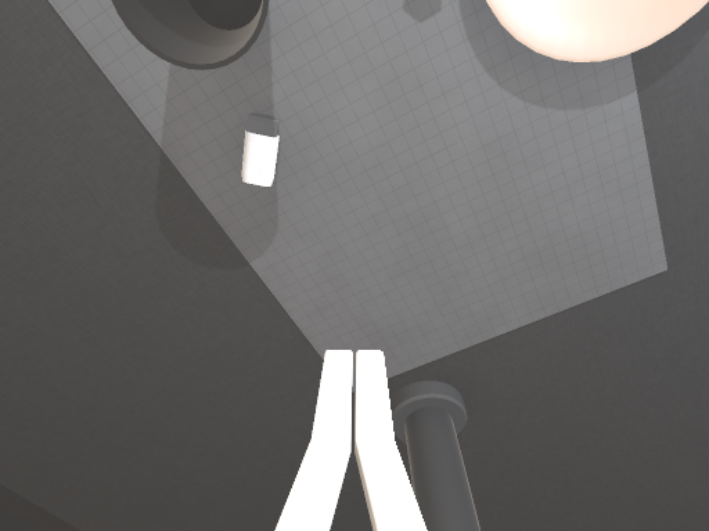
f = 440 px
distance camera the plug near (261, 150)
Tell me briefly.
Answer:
Maybe 0.339 m.
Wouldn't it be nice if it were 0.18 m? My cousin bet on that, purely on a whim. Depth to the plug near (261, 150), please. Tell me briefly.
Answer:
Its depth is about 0.339 m.
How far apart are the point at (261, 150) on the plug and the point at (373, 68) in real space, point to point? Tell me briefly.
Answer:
About 0.104 m.
